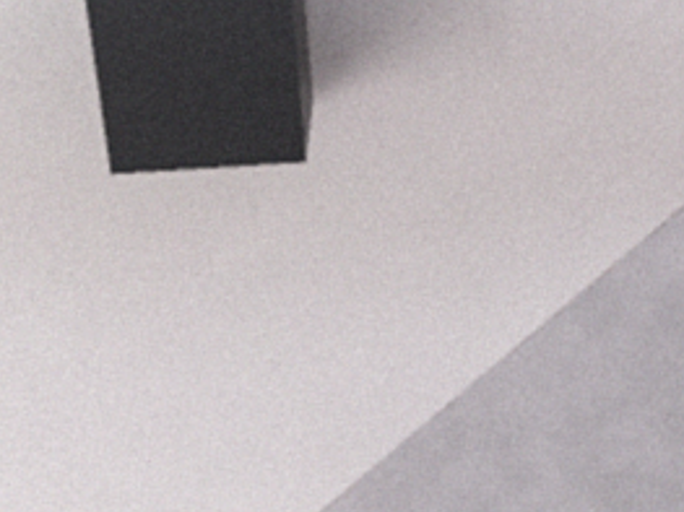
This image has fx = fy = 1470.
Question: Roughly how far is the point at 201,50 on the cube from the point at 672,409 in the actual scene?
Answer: 1232 mm

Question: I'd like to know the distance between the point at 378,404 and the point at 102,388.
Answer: 73 mm

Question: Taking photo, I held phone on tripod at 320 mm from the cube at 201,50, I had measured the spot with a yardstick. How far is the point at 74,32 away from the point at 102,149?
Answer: 31 mm

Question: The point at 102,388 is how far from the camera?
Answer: 407 mm

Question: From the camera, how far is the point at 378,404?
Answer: 407 mm

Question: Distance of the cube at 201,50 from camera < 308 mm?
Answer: no

